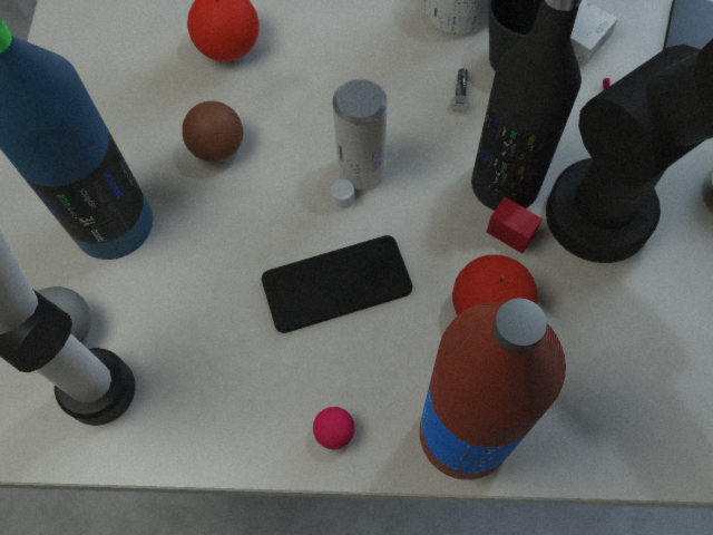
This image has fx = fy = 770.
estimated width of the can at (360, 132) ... 50 mm
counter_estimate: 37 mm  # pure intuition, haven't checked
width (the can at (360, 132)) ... 50 mm
